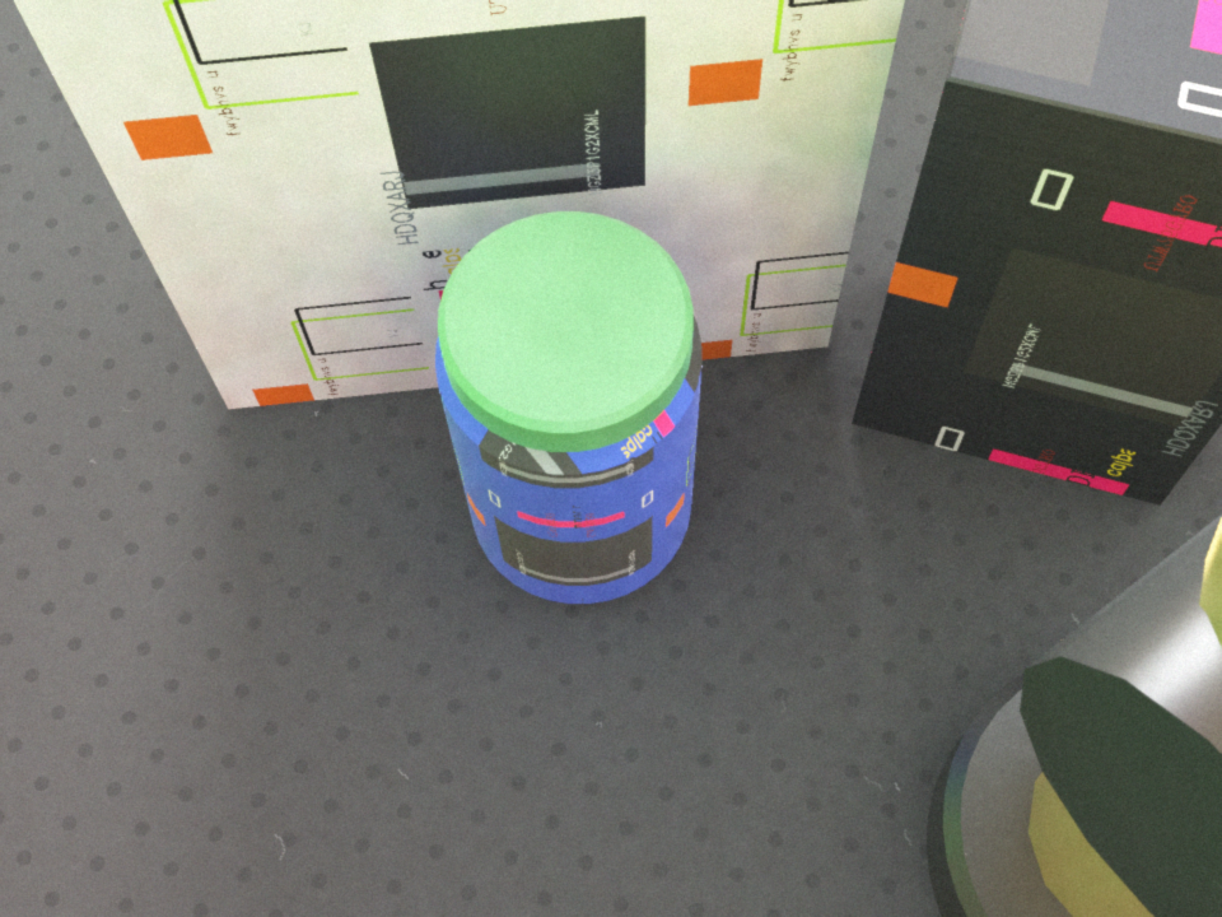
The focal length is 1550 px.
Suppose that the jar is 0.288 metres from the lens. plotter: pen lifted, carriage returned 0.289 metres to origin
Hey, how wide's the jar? Approximately 0.05 metres
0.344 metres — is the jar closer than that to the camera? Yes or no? Yes
